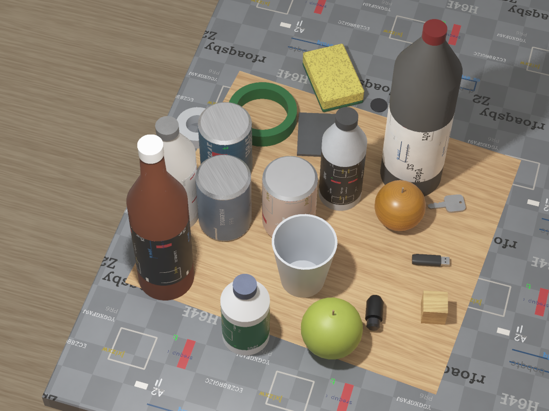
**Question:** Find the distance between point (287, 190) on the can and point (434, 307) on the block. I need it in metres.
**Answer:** 0.25

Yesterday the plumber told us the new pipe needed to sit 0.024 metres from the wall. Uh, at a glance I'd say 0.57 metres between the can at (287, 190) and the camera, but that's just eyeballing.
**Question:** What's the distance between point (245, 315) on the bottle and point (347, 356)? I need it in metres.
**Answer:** 0.16

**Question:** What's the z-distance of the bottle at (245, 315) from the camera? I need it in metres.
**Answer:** 1.59

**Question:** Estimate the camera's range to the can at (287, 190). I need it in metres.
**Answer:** 1.68

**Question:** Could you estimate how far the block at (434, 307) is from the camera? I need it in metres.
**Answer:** 1.67

